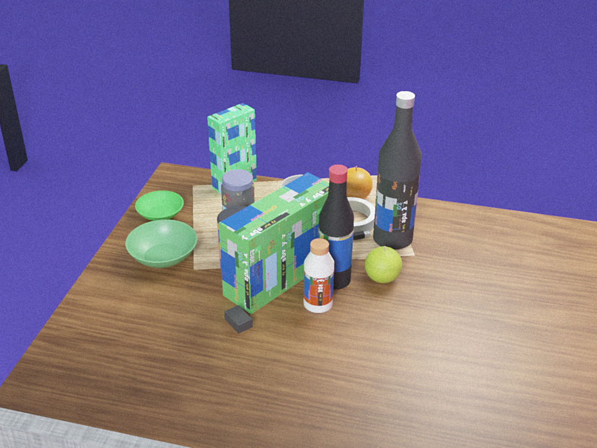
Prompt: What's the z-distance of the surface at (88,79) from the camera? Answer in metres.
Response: Approximately 4.24 m

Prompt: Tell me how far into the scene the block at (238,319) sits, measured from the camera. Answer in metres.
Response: Approximately 1.38 m

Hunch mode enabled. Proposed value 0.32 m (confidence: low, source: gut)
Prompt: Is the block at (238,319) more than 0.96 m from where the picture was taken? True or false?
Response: True

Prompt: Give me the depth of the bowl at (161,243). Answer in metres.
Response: Approximately 1.57 m

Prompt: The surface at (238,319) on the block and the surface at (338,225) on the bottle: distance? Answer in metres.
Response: Approximately 0.23 m

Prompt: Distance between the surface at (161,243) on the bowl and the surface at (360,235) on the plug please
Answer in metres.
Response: Approximately 0.38 m

